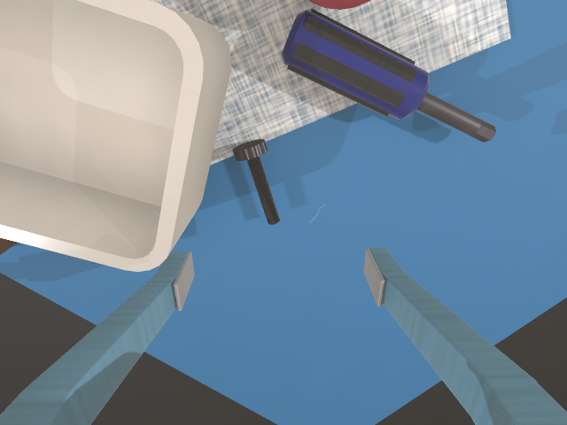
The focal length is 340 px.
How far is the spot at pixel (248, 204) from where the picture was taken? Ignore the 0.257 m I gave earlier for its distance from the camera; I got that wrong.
0.221 m

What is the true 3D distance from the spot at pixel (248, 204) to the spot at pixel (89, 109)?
0.106 m

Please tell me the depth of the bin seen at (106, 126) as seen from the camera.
0.196 m

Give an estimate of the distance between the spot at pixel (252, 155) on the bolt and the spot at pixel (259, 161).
0.011 m

